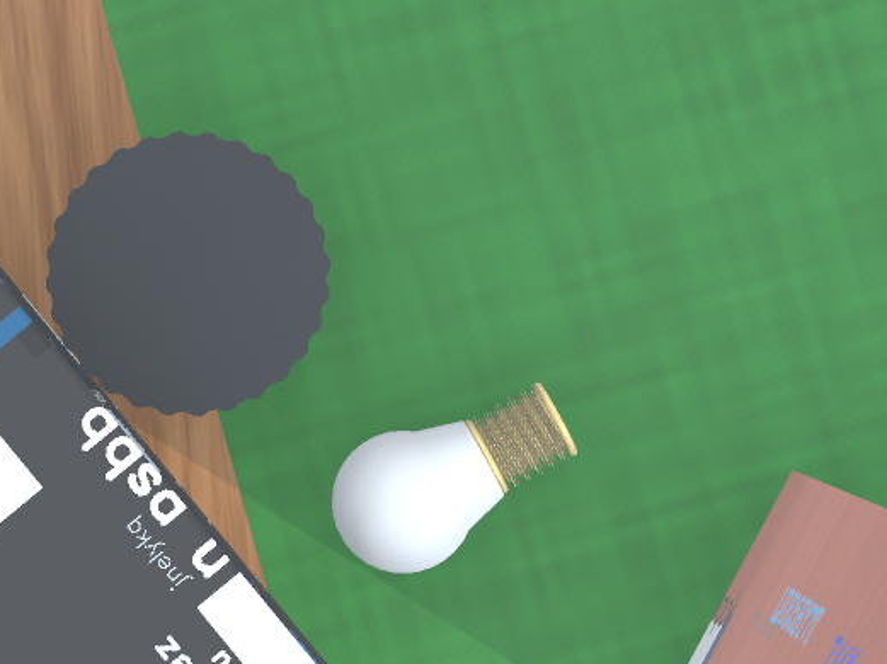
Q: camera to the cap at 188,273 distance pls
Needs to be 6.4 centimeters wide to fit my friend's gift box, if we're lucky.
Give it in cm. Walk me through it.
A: Real size ≈ 4.5 cm
Edges: (54, 238), (321, 309)
Apparent size = √((321 − 54)² + (309 − 238)²) = 276 px
Focal length ≈ 4660 px
Distance from the camera = focal length × real size ÷ apparent size = 4660 × 4.5 ÷ 276 = 76.0 cm
